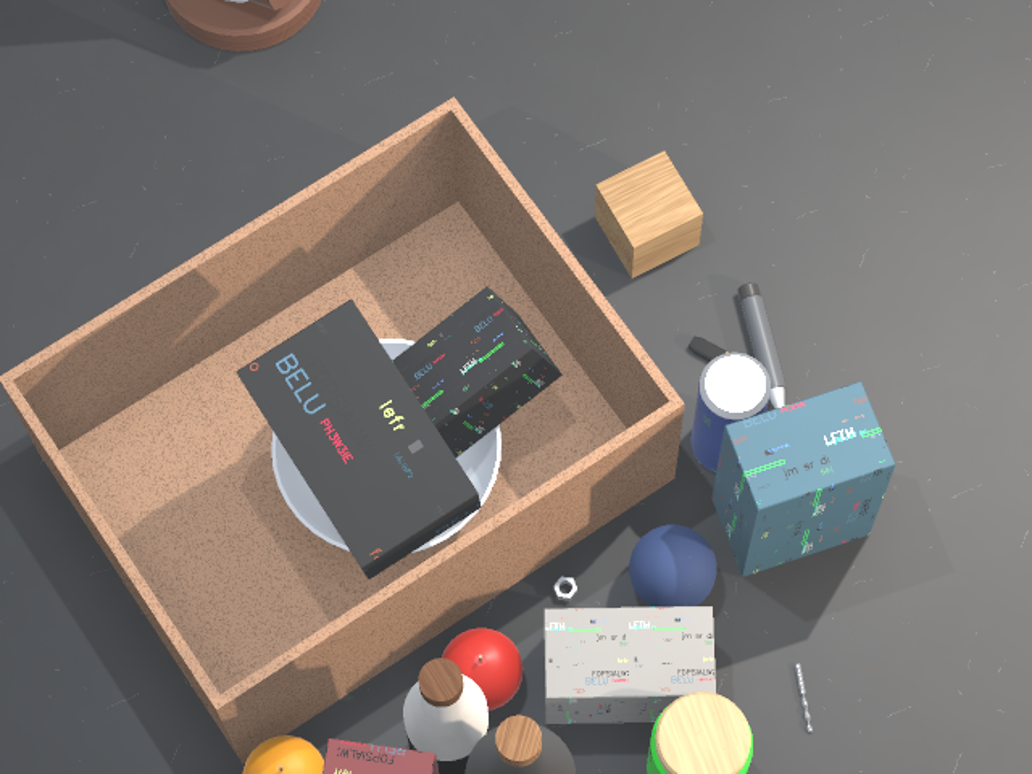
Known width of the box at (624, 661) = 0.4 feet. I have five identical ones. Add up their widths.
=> 2 feet
